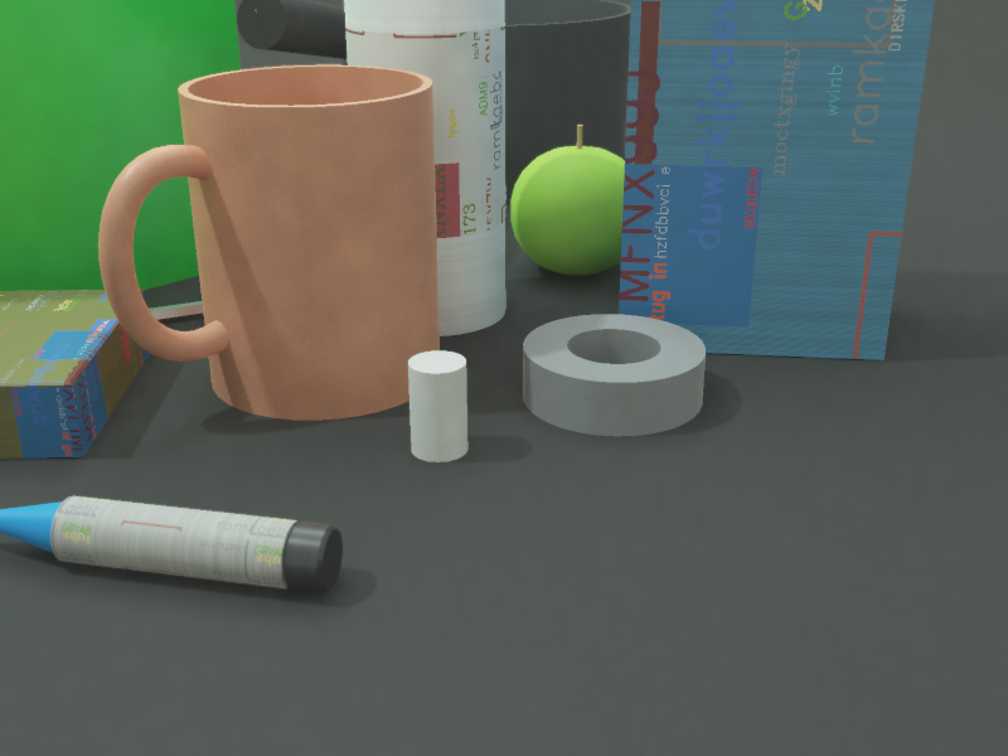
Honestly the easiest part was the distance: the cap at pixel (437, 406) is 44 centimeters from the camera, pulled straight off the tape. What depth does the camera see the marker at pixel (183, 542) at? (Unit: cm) 36.5 centimeters.
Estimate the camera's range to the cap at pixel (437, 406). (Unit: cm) 44 centimeters.
